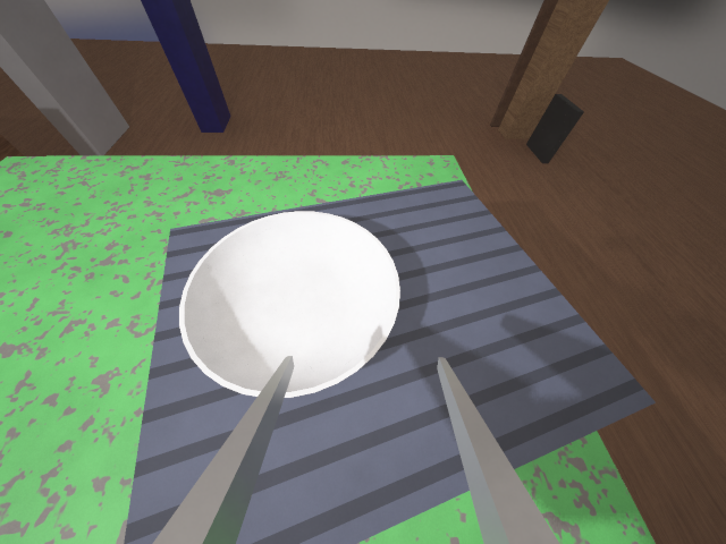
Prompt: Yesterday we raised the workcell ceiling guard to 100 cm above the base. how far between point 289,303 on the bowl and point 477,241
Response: approximately 19.7 cm

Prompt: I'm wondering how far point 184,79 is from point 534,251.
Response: approximately 260.8 cm

